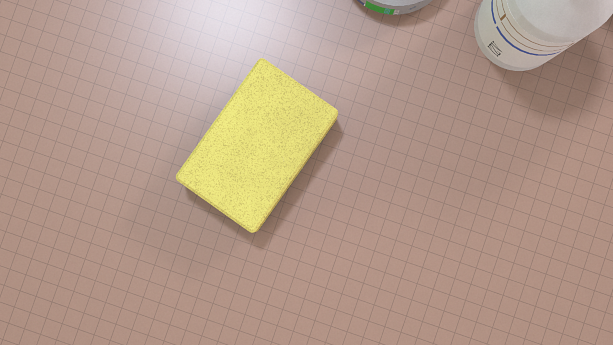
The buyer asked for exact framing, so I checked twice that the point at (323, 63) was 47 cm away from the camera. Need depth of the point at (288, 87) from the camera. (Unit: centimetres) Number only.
44

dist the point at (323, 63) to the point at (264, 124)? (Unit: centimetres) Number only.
5.7

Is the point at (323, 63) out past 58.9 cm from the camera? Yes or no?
no

